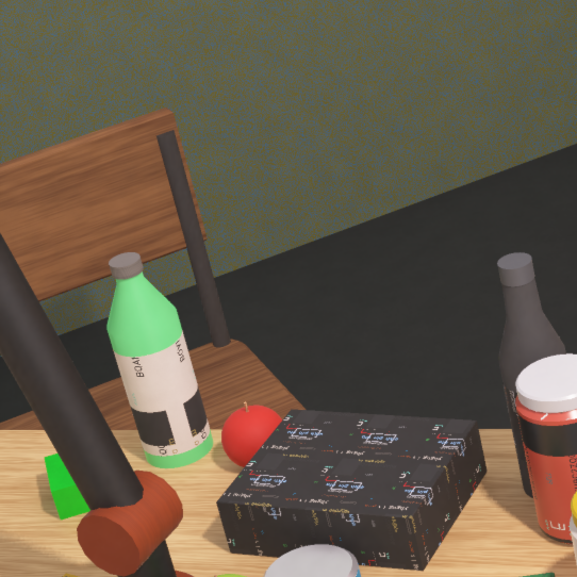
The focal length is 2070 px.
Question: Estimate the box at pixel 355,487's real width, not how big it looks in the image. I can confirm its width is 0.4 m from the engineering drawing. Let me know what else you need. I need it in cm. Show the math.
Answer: True span = 40.0 cm (from the question)
There's nothing to calculate: the width is 40.0 cm.
